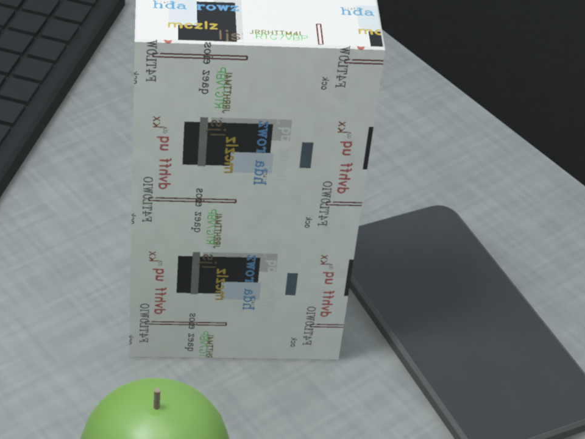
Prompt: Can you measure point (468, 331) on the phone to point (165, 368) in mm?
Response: 142 mm

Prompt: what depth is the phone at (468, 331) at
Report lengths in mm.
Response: 731 mm

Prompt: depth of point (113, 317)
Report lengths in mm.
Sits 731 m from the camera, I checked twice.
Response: Roughly 731 mm. The 731 m figure must have the wrong number or unit.

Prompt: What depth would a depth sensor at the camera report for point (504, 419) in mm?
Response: 693 mm

